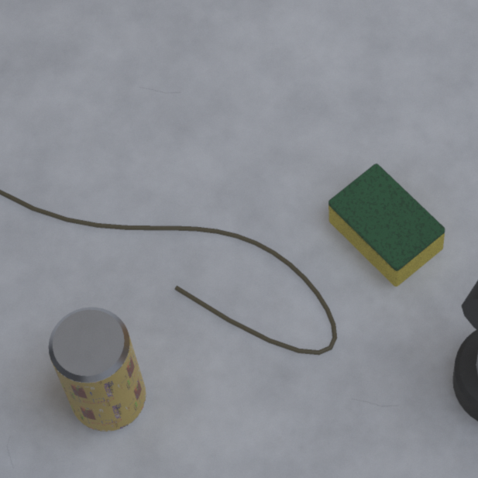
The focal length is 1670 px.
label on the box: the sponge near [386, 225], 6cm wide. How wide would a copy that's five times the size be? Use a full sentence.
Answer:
That would be 30cm.
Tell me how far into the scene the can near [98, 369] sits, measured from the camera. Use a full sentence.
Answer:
The camera sees the can near [98, 369] at a depth of 120cm.
